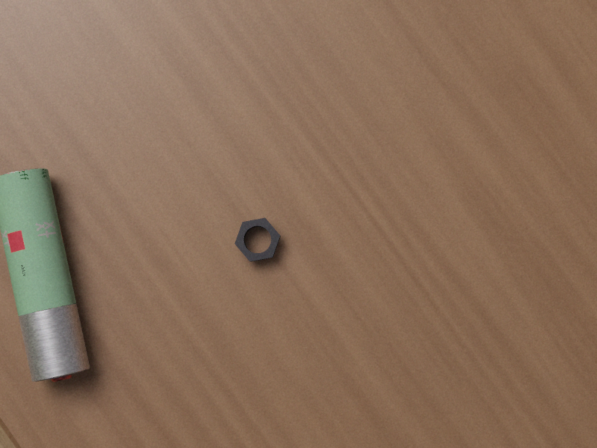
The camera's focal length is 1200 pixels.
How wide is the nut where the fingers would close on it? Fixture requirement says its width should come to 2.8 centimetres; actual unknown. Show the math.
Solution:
Distance from the camera: about 38.2 cm
Edge pixels: (242, 252), (272, 226)
Apparent size = sqrt((272 - 242)^2 + (252 - 226)^2) = 40 px
True size = distance from the camera * apparent size / focal length = 38.2 * 40 / 1200 = 1.3 cm
